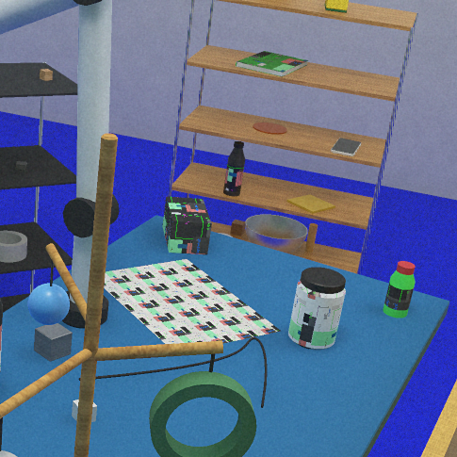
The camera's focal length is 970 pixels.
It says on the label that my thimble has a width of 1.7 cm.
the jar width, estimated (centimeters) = 7.5
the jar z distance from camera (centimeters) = 154.7
